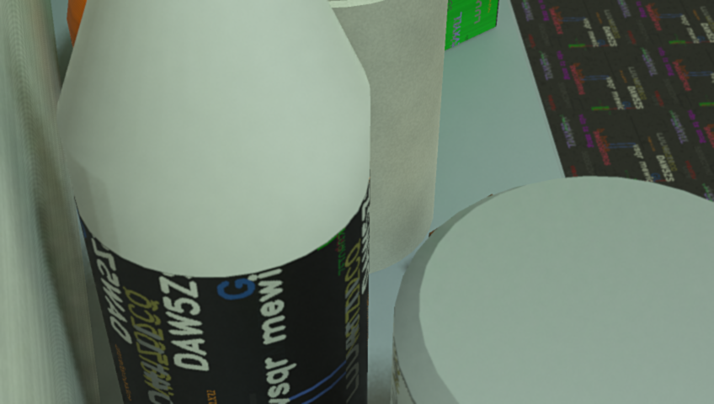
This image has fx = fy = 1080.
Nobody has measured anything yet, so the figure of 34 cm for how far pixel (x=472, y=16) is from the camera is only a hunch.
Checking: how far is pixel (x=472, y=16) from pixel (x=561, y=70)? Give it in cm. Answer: 160 cm
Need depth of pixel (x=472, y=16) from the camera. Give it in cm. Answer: 41 cm
